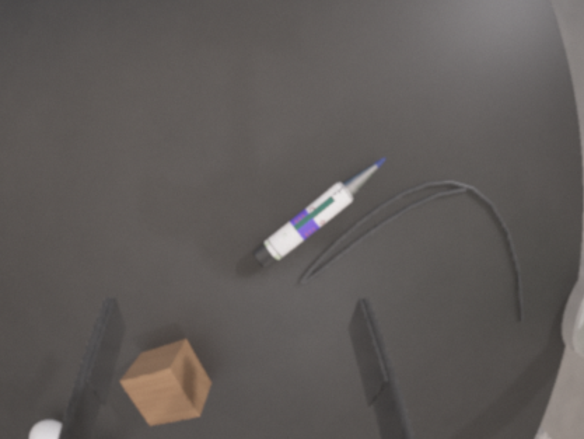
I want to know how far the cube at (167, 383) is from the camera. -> ~188 millimeters
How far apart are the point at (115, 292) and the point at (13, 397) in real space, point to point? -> ~215 millimeters
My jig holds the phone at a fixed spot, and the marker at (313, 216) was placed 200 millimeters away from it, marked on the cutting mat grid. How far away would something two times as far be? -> 400 millimeters
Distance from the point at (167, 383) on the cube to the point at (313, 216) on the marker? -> ~138 millimeters
